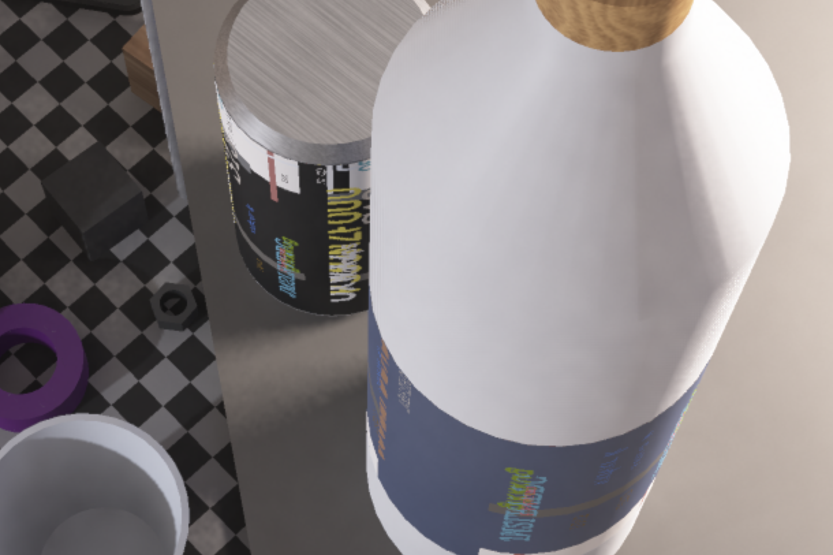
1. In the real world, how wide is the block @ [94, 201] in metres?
0.038 m.
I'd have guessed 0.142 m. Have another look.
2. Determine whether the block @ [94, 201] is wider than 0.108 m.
No.
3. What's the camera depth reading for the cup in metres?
0.88 m.
